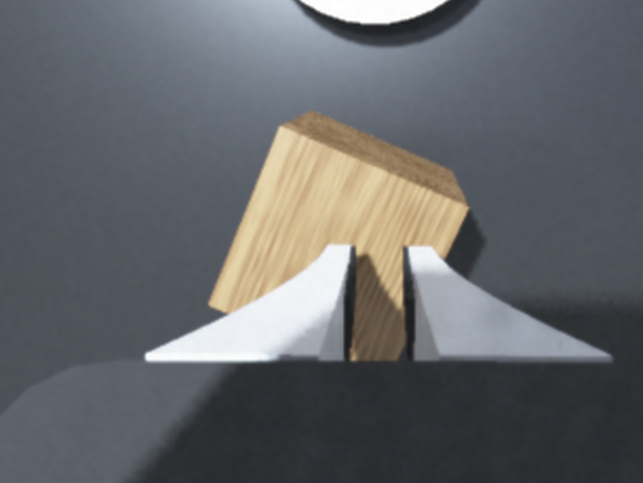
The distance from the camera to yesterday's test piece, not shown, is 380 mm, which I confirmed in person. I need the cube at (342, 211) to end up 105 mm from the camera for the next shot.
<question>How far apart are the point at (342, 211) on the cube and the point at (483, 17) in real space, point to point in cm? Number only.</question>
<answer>9.1</answer>
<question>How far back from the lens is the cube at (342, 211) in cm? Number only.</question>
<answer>16.1</answer>
